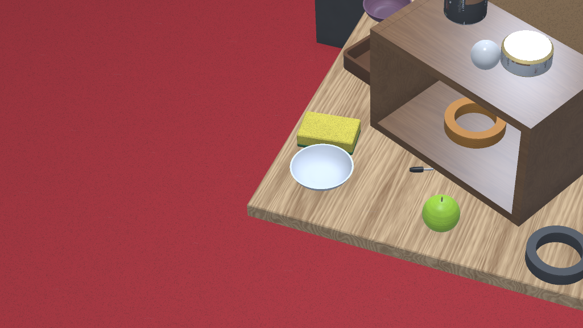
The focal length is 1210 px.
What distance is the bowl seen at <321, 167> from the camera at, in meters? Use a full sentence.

The scene depth at the bowl seen at <321, 167> is 2.14 metres.

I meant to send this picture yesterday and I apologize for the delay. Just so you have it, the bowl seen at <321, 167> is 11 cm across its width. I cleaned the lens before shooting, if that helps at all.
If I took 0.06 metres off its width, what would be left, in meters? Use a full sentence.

It works out to 0.05 metres.

